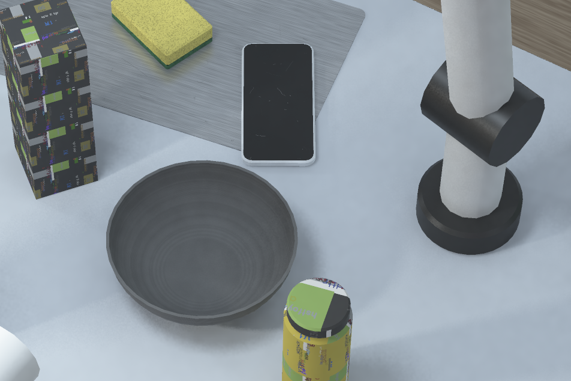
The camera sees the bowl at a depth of 2.25 m.
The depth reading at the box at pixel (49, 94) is 2.17 m.
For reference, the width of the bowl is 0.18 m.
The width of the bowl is 0.18 m.
